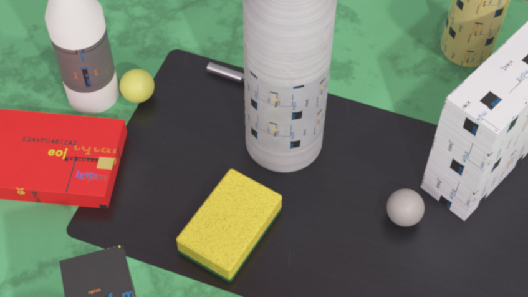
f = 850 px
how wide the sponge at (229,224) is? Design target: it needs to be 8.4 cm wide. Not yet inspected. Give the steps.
Distance from the camera ~ 87.6 cm
Edges: (202, 204), (258, 243)
Span in the image = sqrt((258 - 202)**2 + (243 - 204)**2) = 68 px
Physical span = distance from the camera * span in the image / focal length = 87.6 * 68 / 850 = 7.0 cm
